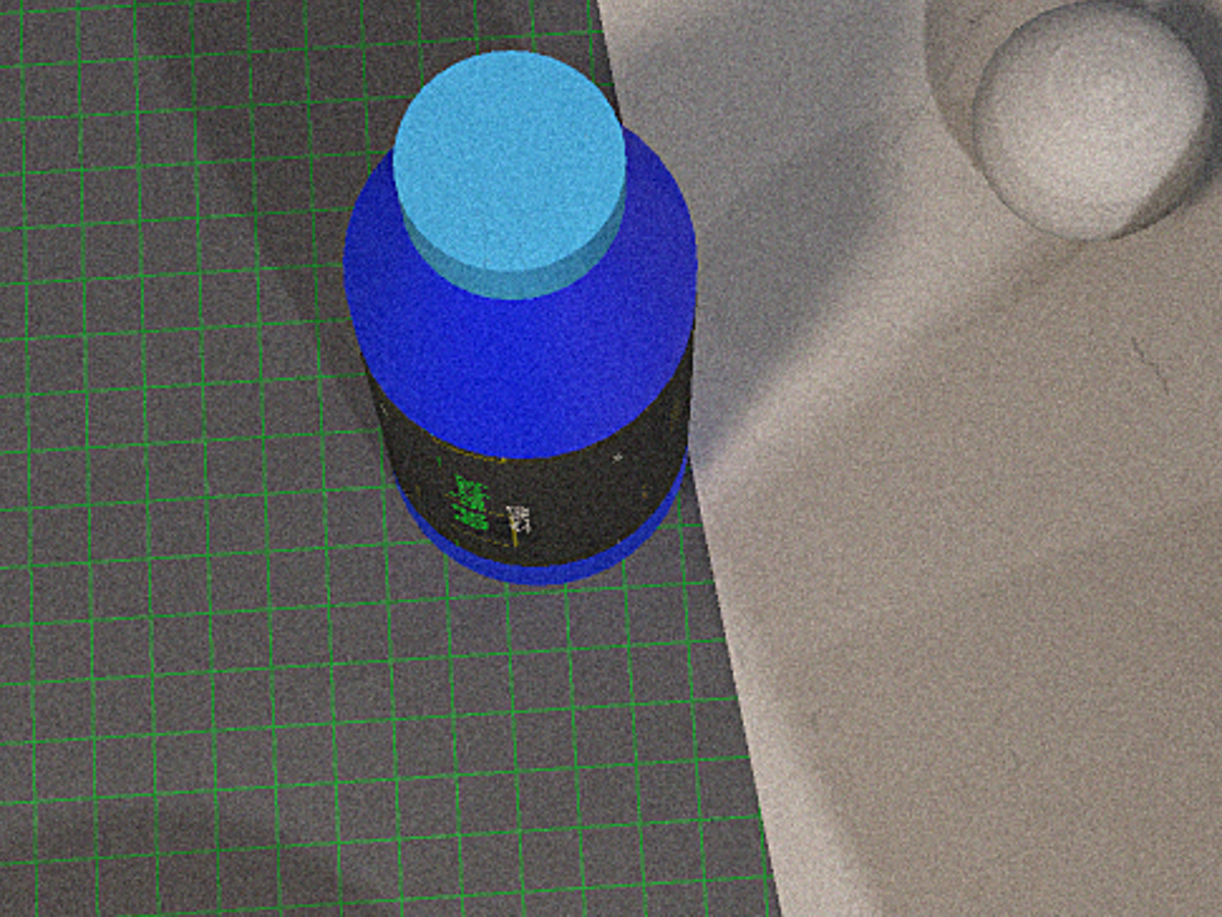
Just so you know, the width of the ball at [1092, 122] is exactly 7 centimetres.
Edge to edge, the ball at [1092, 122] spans 7 centimetres.
